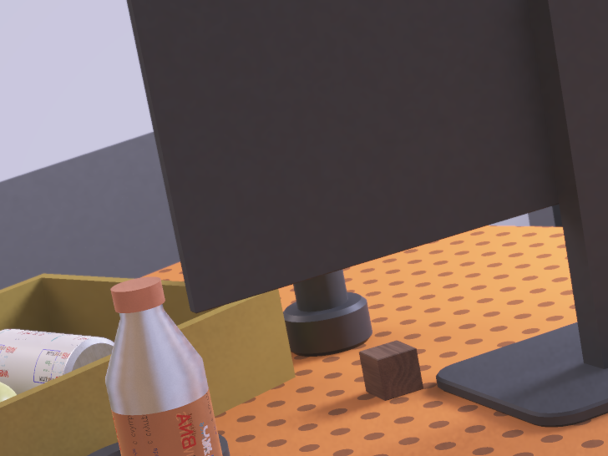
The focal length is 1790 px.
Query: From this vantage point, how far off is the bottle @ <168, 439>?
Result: approximately 104.1cm
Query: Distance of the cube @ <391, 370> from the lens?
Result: approximately 131.7cm
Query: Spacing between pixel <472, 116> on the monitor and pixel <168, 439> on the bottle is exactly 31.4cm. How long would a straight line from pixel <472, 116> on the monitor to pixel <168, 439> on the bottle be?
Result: 31.4cm
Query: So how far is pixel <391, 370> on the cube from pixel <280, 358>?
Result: approximately 11.5cm
